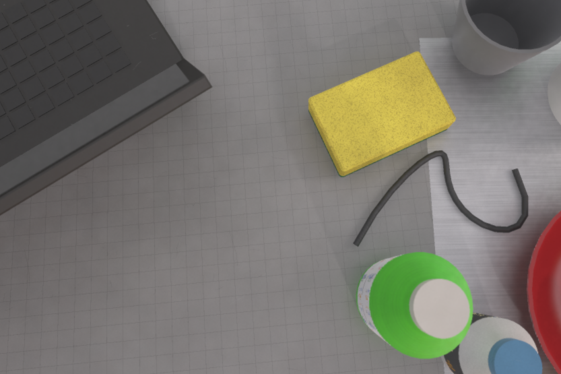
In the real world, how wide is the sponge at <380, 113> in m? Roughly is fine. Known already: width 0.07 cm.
That 0.07 cm doesn't fit this picture. I'd estimate 0.07 meters.
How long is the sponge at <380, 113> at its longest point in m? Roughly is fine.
about 0.11 meters
